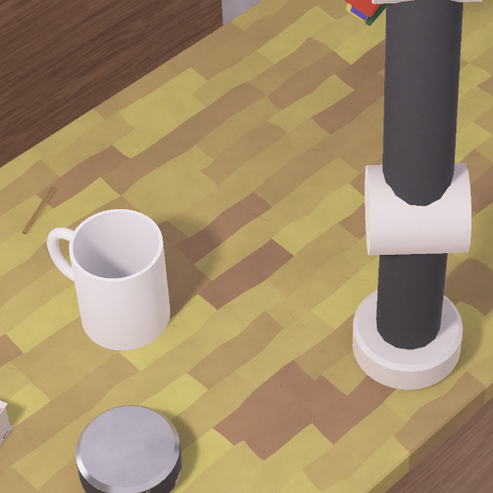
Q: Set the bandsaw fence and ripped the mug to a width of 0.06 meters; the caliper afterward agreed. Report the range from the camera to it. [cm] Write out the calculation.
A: Actual span = 6.0 cm, as given
Edges: (77, 295), (164, 264)
Span in the image = sqrt((164 - 77)^2 + (295 - 264)^2) = 92 px
Focal length ≈ 1600 px
Depth = focal length * actual span / span in the image = 1600 * 6.0 / 92 = 104.3 cm
